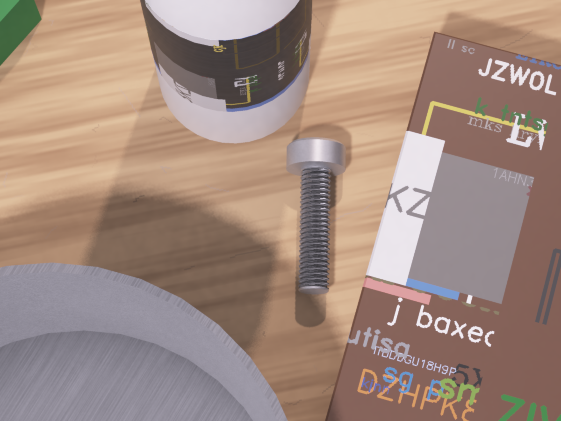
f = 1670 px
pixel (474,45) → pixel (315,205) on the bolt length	8 cm
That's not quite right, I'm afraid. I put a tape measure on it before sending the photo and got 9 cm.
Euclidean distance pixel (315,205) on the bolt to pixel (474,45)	9 cm
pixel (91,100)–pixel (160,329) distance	12 cm
